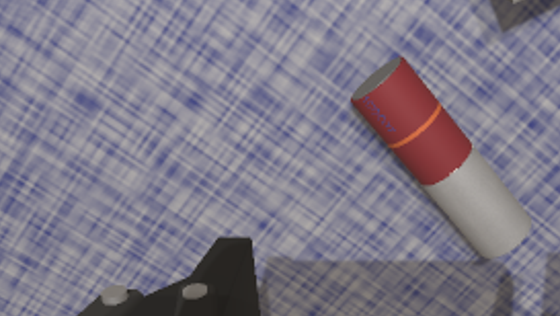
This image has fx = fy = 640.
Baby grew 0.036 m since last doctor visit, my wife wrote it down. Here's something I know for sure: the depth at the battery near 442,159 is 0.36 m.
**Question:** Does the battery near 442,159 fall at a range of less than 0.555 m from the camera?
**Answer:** Yes

